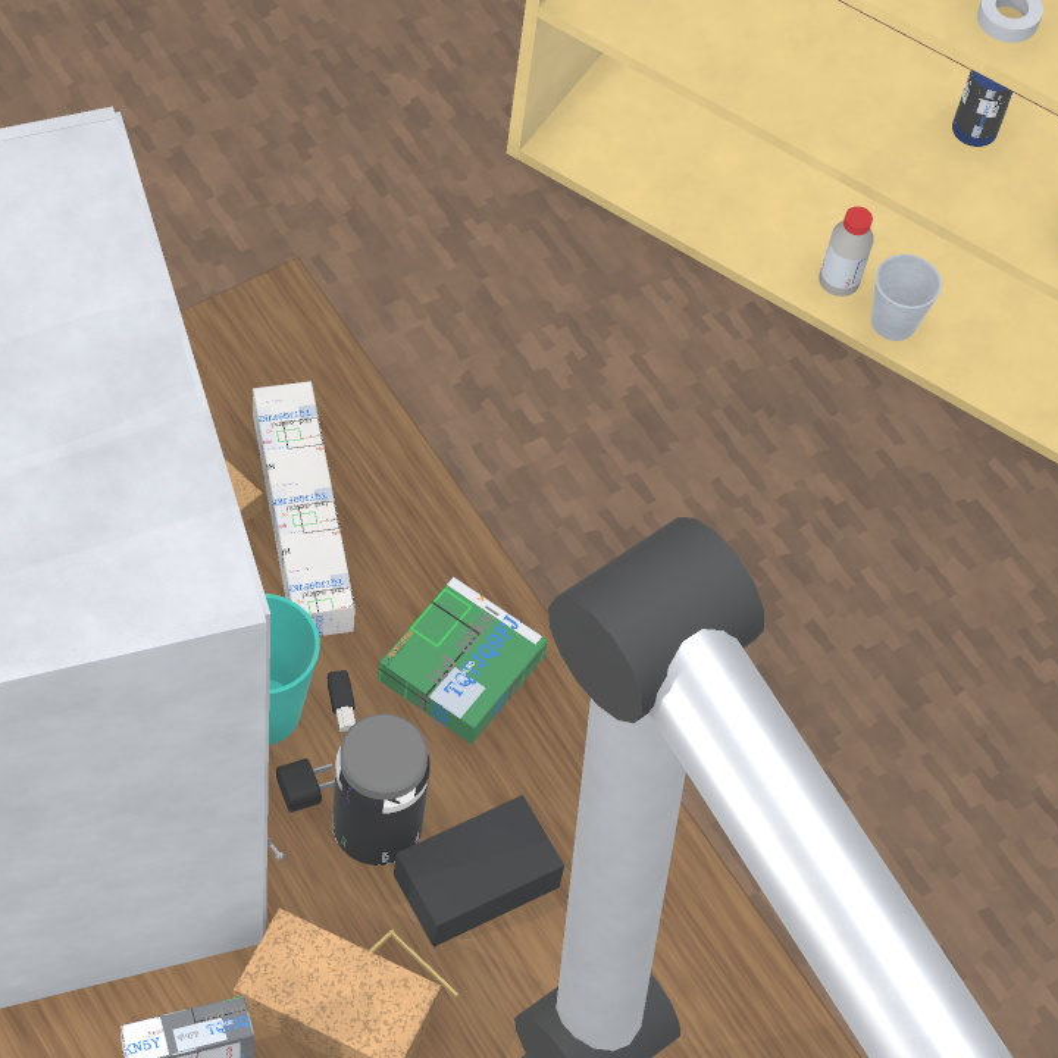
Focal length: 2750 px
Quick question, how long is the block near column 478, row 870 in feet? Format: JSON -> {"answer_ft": 0.3}
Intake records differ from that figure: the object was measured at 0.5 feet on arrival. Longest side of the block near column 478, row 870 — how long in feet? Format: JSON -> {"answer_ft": 0.5}
